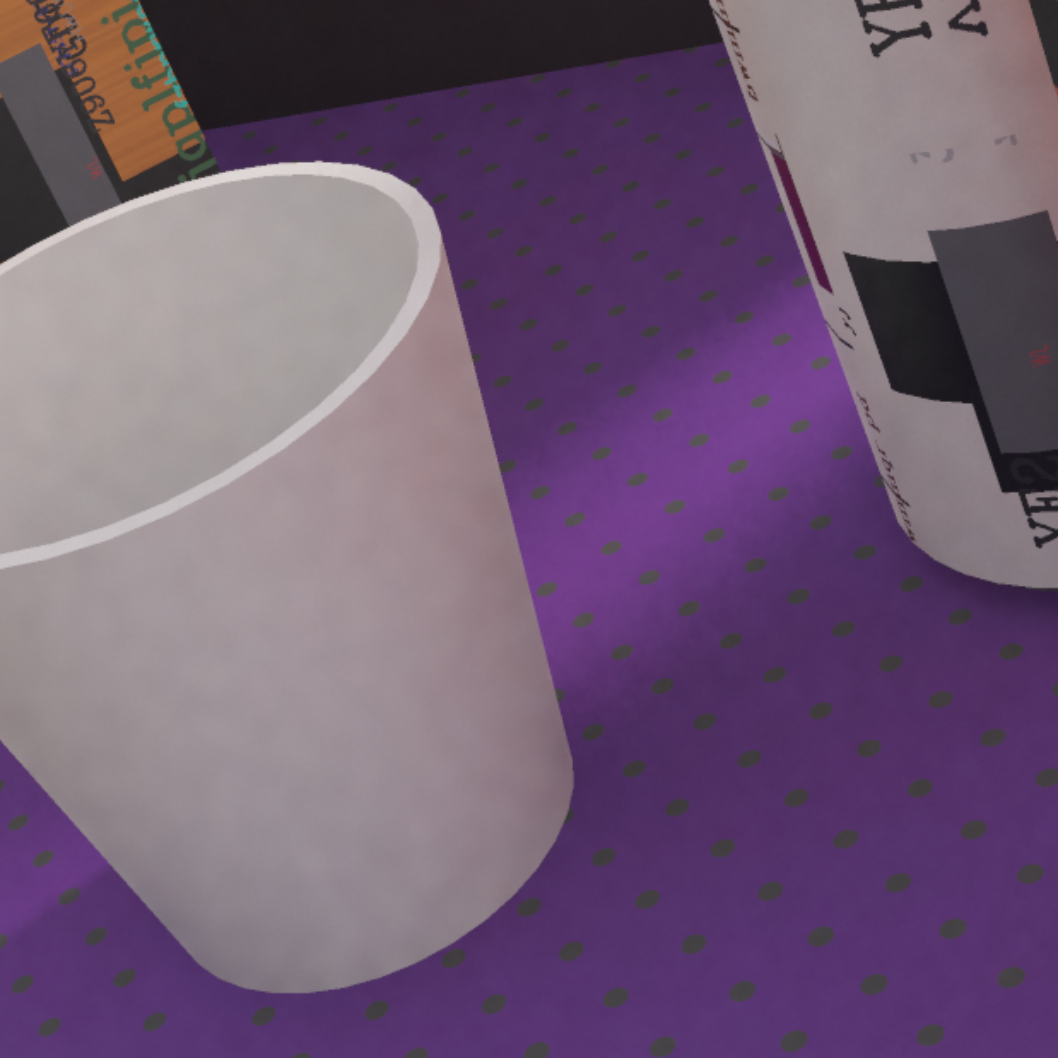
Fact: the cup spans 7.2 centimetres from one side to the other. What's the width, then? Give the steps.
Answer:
Physical size = 7.2 cm (as stated)
There's nothing to calculate: the width is 7.2 cm.
